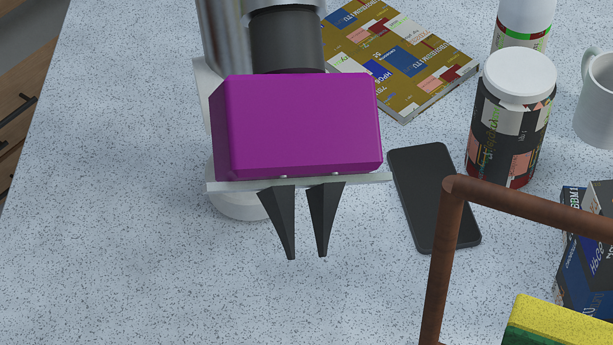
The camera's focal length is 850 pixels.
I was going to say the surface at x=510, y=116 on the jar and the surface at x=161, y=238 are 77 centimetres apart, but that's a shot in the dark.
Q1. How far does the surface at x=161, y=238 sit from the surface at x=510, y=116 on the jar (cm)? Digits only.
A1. 38.1

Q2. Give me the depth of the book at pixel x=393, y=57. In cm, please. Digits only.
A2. 104.6

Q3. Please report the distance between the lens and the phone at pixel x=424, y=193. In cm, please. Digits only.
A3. 91.6

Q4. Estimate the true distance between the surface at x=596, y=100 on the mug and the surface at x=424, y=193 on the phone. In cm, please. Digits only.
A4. 21.2

